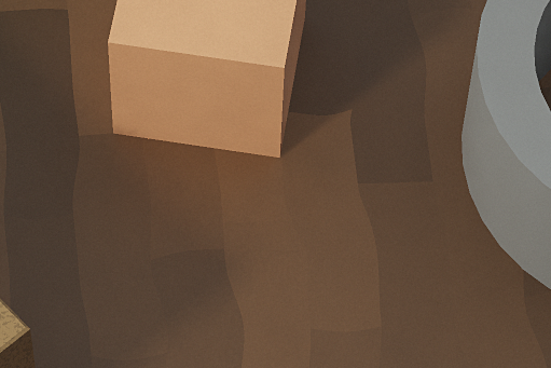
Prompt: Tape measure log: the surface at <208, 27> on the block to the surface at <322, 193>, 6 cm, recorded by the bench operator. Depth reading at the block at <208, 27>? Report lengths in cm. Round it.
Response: 67 cm.

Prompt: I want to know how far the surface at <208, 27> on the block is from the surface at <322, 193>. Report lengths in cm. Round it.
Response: 6 cm.

